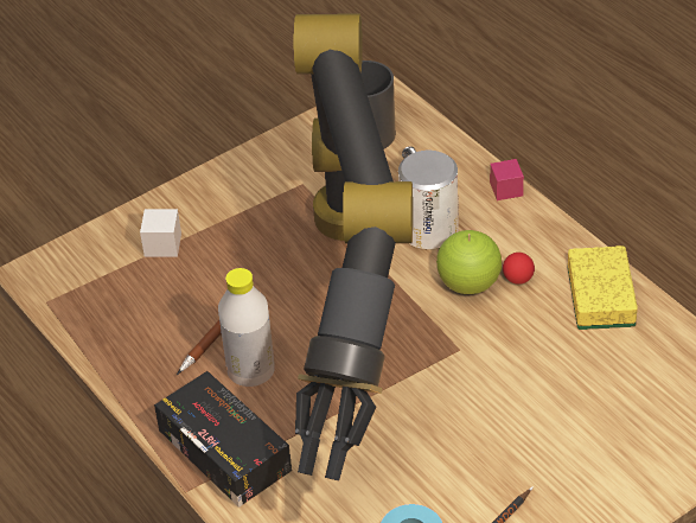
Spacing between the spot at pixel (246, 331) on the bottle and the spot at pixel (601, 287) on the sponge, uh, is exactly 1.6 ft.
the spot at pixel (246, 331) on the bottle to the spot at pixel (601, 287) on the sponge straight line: 1.6 ft
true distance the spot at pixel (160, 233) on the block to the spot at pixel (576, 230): 1.9 ft
